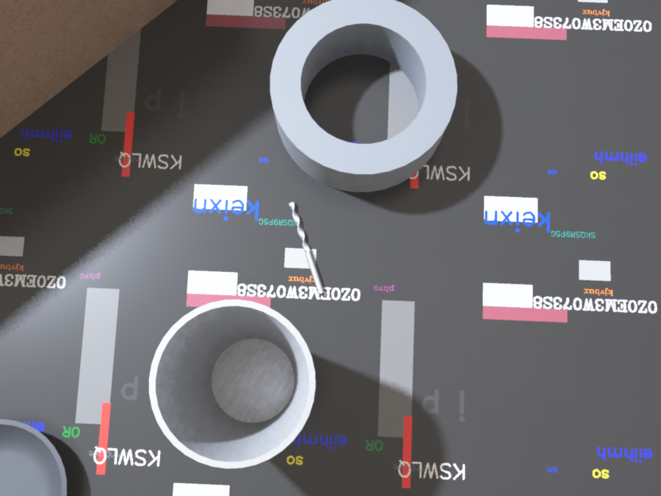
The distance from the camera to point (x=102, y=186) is 0.52m.
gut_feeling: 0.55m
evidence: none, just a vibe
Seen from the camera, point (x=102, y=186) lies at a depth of 0.52m.
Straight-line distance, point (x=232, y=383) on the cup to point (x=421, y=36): 0.24m.
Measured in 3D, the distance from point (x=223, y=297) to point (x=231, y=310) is 0.1m.
